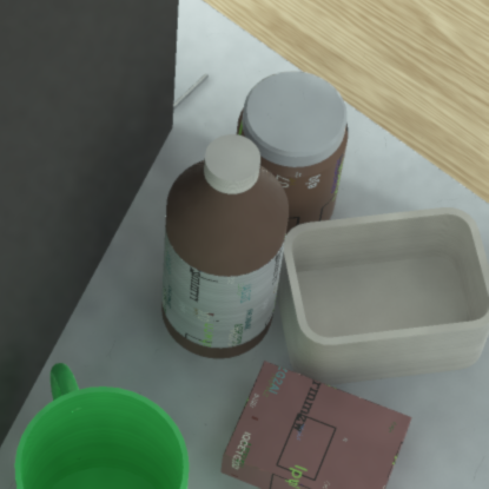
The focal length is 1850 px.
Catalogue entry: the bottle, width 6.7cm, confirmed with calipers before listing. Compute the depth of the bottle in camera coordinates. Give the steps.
True size ≈ 6.7 cm (as stated)
Edge pixels: (165, 243), (283, 250)
Size in the image = sqrt((283 - 165)^2 + (250 - 243)^2) = 118 px
Distance = focal length * true size / size in the image = 1850 * 6.7 / 118 = 105.0 cm
